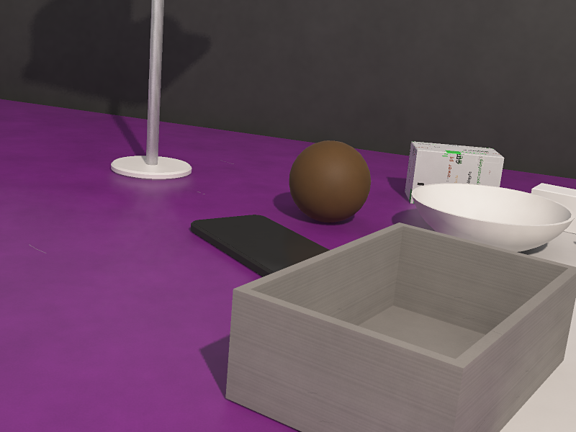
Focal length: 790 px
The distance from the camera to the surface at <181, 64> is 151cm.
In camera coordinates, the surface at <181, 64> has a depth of 151cm.
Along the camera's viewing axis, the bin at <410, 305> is 67cm out.
